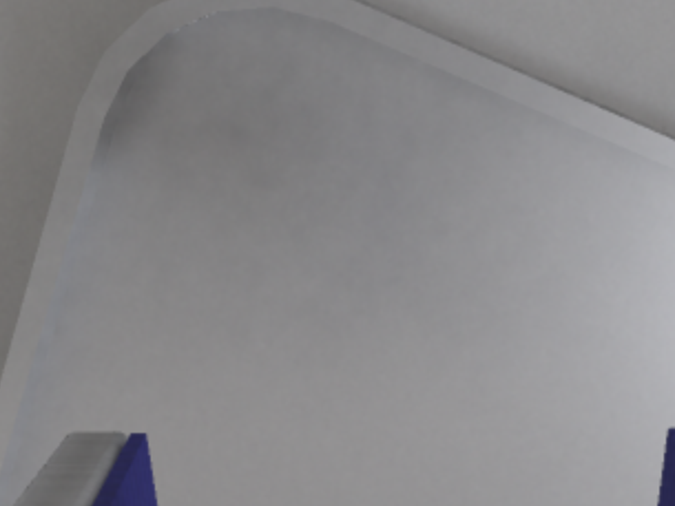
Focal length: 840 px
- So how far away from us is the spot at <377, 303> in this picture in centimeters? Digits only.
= 16.3
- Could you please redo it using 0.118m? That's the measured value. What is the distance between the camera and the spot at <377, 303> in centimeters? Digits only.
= 11.8
